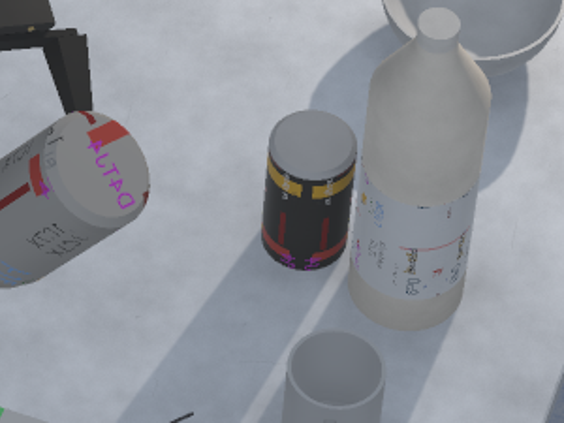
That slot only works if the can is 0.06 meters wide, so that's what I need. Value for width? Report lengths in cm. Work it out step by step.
Distance from the camera ≈ 335.0 cm
Edge pixels: (266, 186), (350, 194)
Size in the image = √((350 − 266)² + (194 − 186)²) = 84 px
Focal length ≈ 4480 px
Physical size = distance from the camera × size in the image / focal length = 335.0 × 84 / 4480 = 6.3 cm
